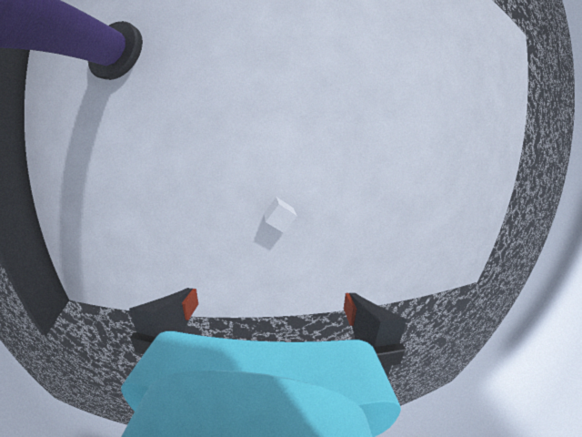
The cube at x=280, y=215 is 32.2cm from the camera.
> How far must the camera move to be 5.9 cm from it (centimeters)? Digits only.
26.3
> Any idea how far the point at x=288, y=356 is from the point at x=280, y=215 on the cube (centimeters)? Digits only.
25.4
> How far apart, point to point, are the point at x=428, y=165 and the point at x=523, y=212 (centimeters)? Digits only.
259.4
